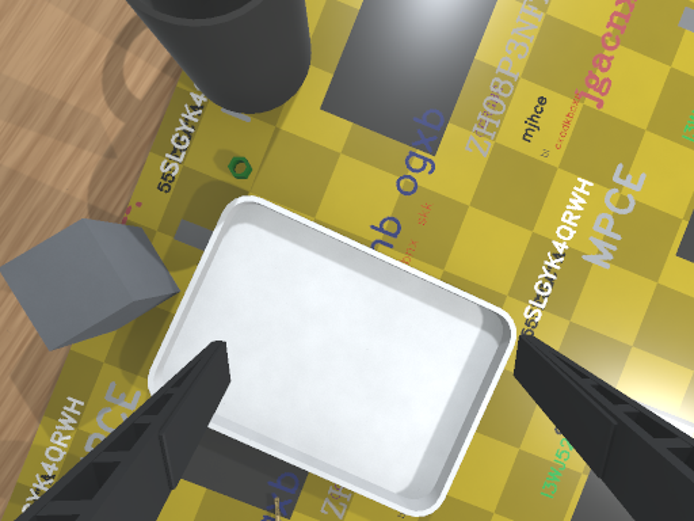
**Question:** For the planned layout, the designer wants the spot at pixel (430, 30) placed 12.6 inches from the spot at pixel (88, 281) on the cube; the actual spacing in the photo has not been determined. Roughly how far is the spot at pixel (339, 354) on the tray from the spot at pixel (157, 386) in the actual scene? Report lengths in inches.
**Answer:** 4.7 inches

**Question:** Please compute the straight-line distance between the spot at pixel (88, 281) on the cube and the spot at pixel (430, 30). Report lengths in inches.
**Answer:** 10.2 inches

